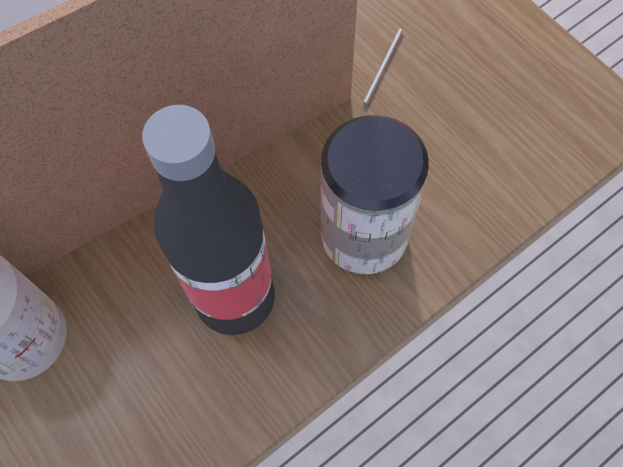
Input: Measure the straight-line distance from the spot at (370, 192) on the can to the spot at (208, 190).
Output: Going straight from the spot at (370, 192) on the can to the spot at (208, 190) covers 11.7 centimeters.
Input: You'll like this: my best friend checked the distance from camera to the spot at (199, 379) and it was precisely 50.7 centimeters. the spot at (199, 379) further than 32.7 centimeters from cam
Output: yep
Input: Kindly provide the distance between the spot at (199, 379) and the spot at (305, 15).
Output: In the real scene, the spot at (199, 379) and the spot at (305, 15) are separated by 26 centimeters, point to point.
